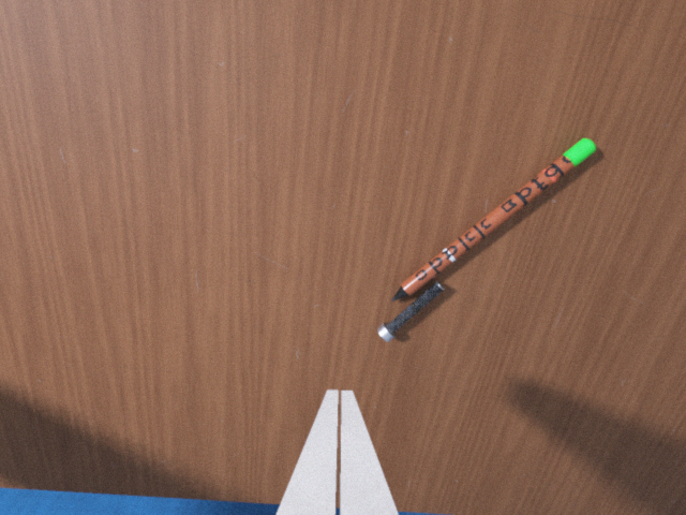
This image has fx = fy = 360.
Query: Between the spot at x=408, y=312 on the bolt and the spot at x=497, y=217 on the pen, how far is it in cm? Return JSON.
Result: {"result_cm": 6.2}
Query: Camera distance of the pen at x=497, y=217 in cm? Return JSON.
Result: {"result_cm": 16.3}
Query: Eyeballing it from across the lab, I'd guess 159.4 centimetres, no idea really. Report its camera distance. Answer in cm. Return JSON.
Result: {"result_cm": 16.3}
